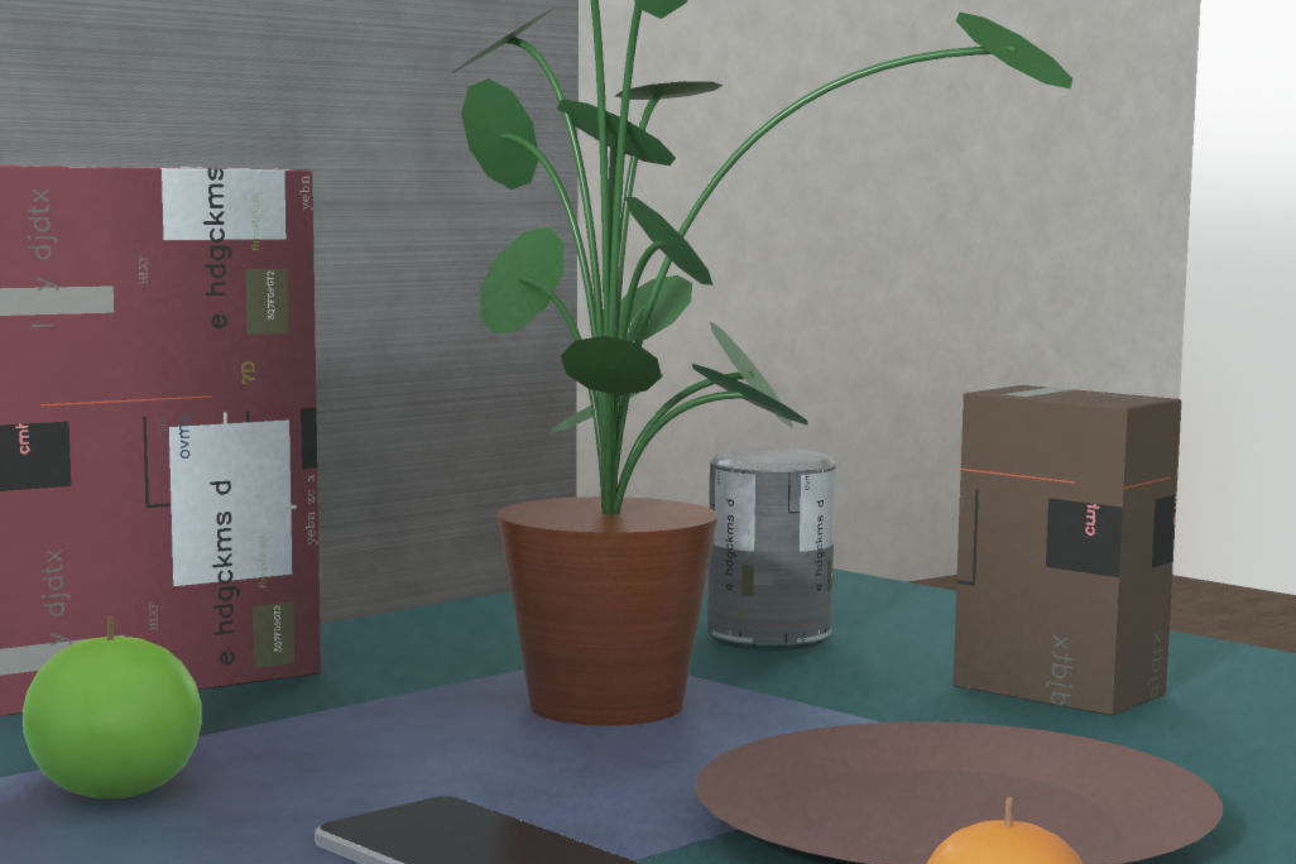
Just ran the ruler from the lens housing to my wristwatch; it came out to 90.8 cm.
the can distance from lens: 125.3 cm
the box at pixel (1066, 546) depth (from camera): 113.5 cm
